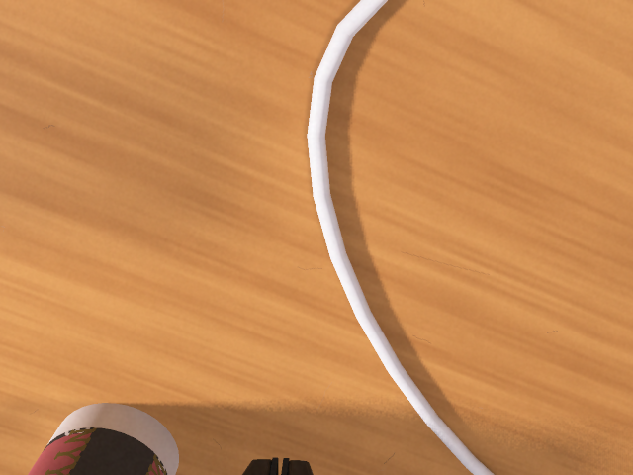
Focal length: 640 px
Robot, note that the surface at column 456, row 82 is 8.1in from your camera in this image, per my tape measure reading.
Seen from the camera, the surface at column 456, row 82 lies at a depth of 8.1in.
